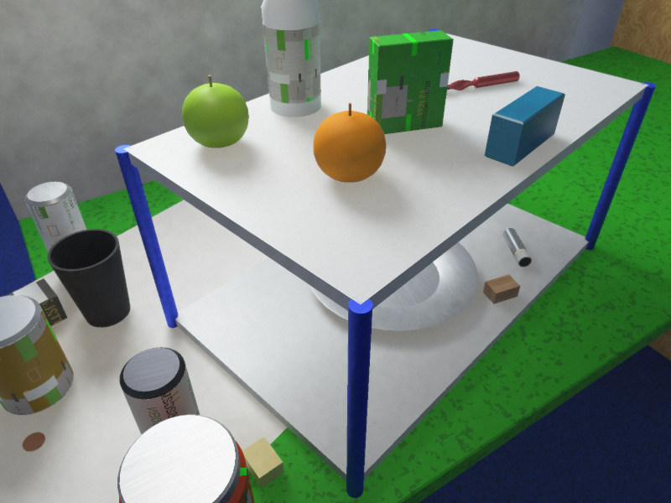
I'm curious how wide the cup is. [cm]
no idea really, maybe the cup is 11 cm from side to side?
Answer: around 6.9 cm
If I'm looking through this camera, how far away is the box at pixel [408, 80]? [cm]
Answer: around 49.8 cm
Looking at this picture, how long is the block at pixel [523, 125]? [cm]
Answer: around 9.3 cm
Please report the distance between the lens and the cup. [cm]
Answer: around 60.2 cm
